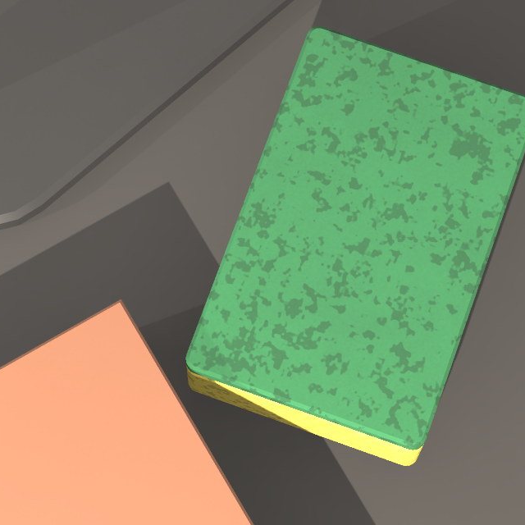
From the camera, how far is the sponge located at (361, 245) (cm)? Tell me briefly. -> The camera is separated from the sponge located at (361, 245) by 61.3 cm.
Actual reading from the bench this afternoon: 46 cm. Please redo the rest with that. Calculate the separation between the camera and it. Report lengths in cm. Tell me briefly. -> The sponge located at (361, 245) sits 46 cm from the camera.
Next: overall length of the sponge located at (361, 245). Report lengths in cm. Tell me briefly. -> Along its longest axis, the sponge located at (361, 245) measures 8.2 cm.
